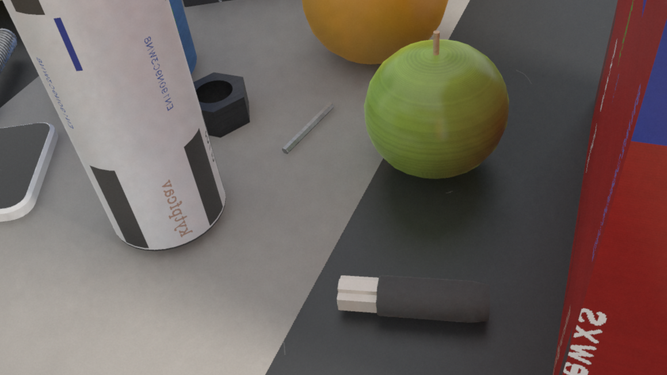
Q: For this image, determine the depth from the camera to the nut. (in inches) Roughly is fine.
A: That's 13 inches.
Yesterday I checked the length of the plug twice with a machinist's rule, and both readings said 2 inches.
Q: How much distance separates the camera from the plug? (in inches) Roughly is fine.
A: The camera is 9 inches from the plug.
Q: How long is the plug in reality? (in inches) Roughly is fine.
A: 2 inches end to end.
